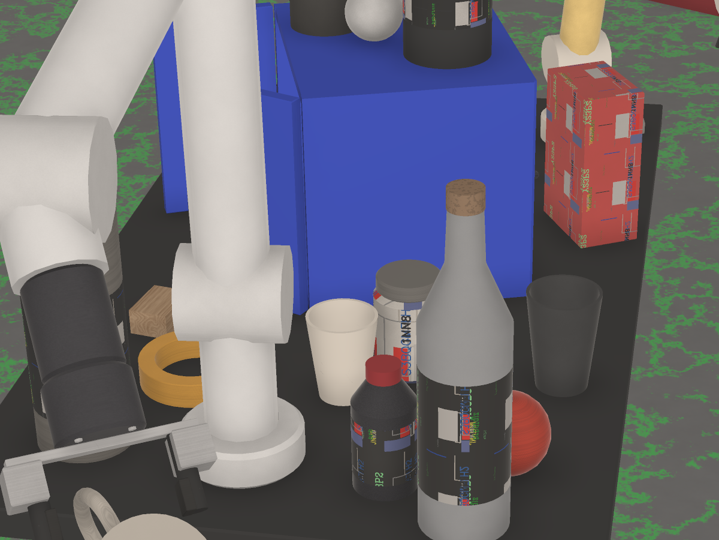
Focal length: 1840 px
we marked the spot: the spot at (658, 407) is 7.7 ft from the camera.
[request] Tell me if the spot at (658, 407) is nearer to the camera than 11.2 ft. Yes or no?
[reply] Yes
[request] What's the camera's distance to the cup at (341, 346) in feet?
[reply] About 4.1 ft
